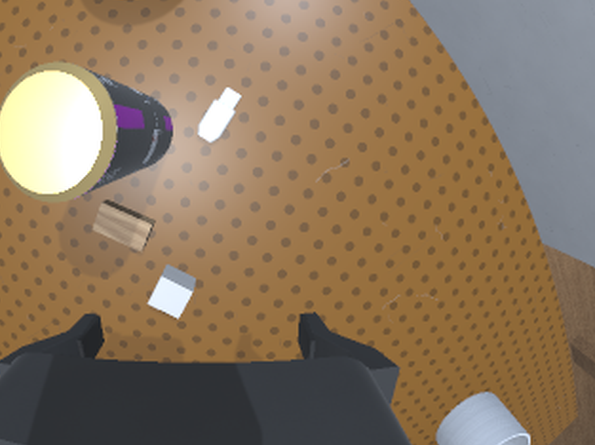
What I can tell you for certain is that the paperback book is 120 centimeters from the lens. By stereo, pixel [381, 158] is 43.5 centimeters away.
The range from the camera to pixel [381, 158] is 43.5 centimeters.
